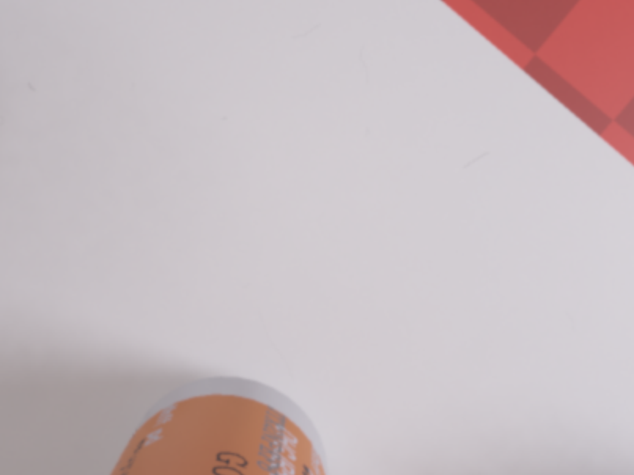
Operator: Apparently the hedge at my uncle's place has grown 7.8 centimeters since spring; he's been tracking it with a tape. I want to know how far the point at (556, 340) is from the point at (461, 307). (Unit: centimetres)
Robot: The distance from the point at (556, 340) to the point at (461, 307) is 3.2 centimeters.
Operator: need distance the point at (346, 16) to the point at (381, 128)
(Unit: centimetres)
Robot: Going straight from the point at (346, 16) to the point at (381, 128) covers 3.5 centimeters.
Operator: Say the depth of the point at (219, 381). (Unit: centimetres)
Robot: The camera depth at the point at (219, 381) is 25.6 centimeters.
